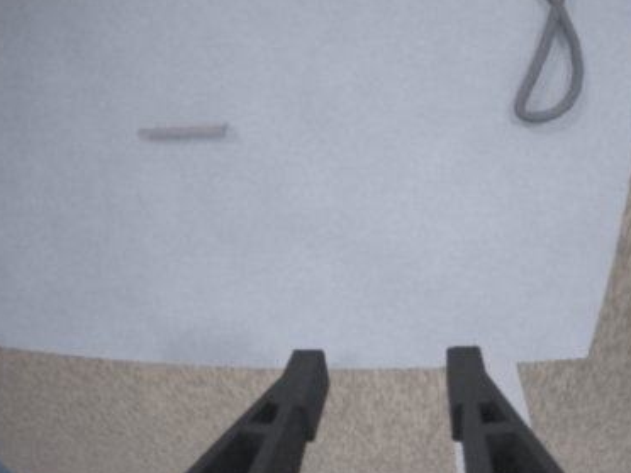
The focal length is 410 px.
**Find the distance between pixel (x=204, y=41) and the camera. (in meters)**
The camera is 0.135 m from pixel (x=204, y=41).

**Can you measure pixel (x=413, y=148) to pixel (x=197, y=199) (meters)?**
roughly 0.087 m

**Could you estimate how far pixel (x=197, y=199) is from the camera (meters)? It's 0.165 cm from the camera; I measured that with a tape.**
0.165 cm can't be right. It looks like about 0.165 m.

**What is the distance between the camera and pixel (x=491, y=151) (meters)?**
Estimated at 0.131 m.

